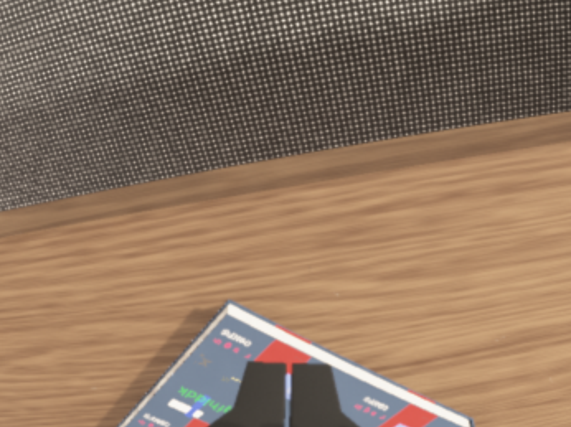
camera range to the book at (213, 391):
0.31m.
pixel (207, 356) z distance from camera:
0.29m.
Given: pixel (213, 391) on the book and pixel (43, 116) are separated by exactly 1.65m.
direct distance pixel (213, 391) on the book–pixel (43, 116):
1.65m.
